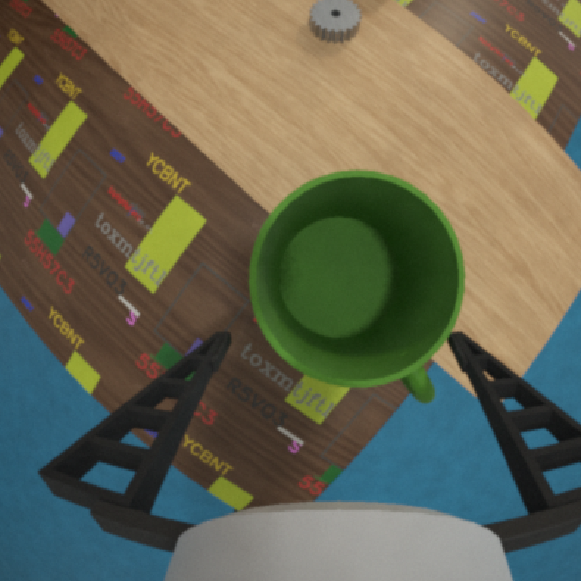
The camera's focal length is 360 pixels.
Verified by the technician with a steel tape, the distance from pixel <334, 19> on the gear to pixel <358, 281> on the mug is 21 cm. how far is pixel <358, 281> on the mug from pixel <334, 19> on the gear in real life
21 cm, as you mentioned.

